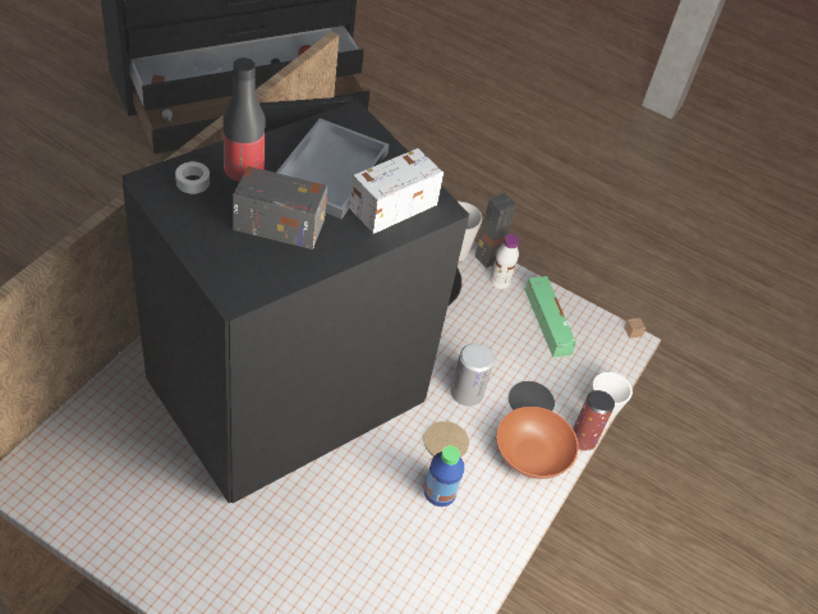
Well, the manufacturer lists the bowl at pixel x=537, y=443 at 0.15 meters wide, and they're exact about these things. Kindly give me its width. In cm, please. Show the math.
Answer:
Real size ≈ 15.0 cm (your figure)
No estimate is needed, so the answer is 15.0 cm.
